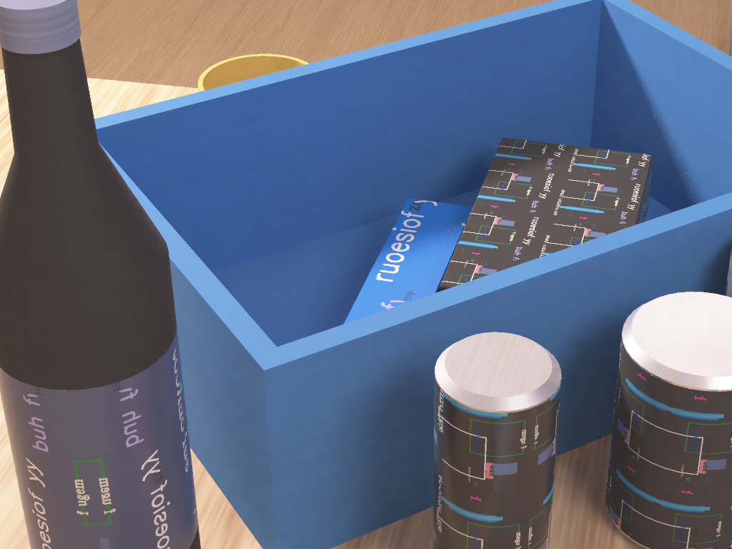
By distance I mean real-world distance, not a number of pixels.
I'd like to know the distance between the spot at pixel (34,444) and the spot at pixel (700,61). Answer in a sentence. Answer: Measured point to point, the spot at pixel (34,444) and the spot at pixel (700,61) are 19.3 inches apart.
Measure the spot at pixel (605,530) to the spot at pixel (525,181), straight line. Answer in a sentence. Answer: From the spot at pixel (605,530) to the spot at pixel (525,181) it is 9.7 inches.
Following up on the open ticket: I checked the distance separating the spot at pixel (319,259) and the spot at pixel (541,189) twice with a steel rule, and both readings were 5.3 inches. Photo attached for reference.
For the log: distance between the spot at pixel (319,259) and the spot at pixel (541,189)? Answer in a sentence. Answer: The direct distance between the spot at pixel (319,259) and the spot at pixel (541,189) works out to 5.3 inches.
